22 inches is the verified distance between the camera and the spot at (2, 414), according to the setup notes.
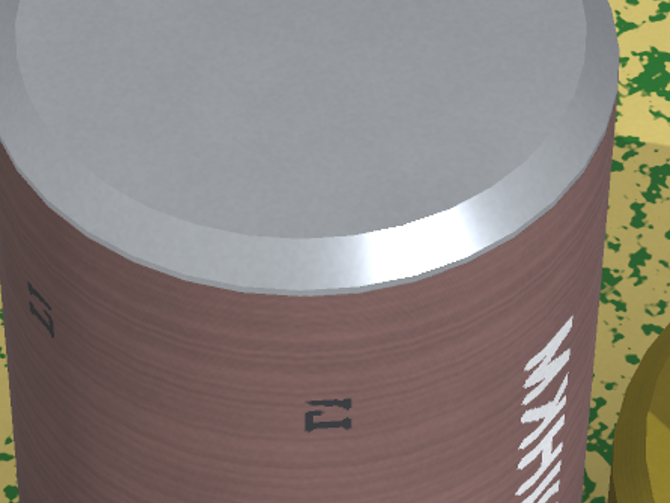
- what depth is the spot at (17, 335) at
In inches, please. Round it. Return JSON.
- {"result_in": 19}
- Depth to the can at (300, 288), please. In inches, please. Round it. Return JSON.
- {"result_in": 17}
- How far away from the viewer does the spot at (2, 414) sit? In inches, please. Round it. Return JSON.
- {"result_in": 22}
